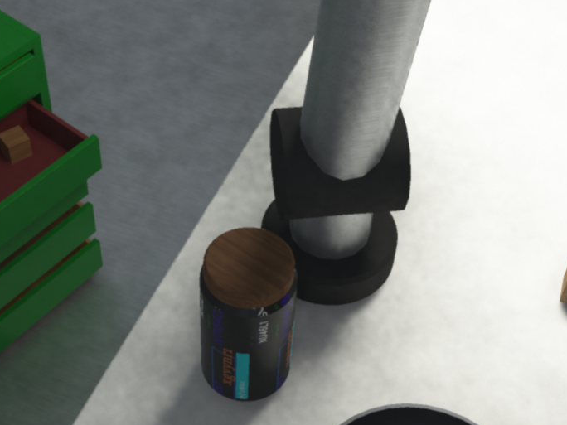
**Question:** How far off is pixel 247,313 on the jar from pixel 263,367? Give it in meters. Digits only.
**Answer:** 0.07

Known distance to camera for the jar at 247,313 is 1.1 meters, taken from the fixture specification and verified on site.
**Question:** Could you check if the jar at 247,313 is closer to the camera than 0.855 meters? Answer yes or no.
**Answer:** No

